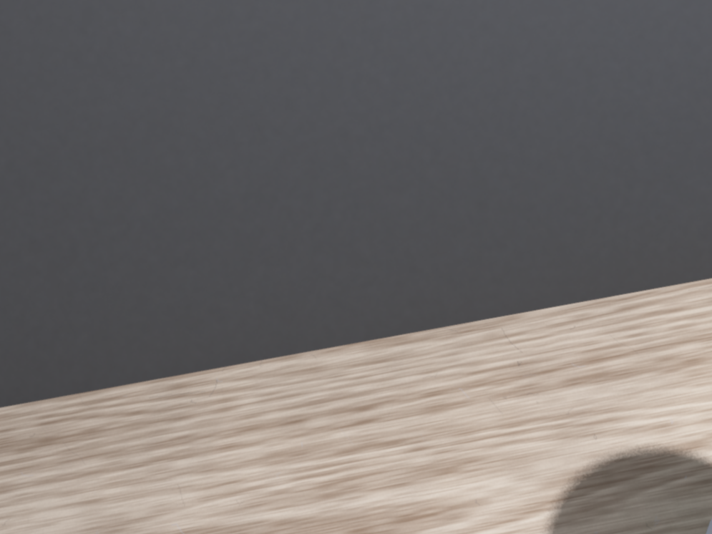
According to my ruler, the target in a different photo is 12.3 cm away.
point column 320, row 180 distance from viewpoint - 43.7 cm
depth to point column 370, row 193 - 44.7 cm
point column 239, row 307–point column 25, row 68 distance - 16.1 cm
